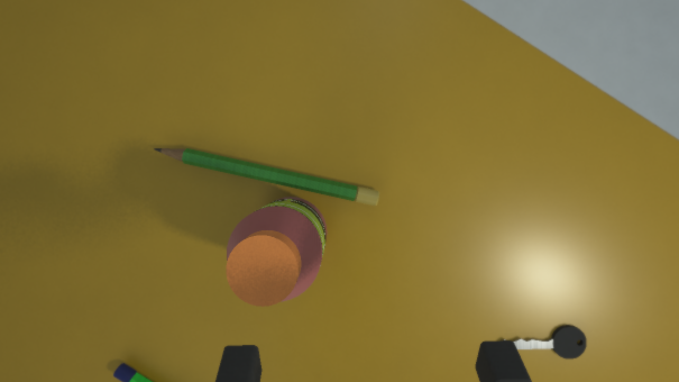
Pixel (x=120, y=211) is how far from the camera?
26.6 centimeters.
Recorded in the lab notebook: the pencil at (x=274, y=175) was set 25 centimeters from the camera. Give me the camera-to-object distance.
25 centimeters.
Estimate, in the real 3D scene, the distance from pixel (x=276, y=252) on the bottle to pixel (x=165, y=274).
13.2 centimeters.
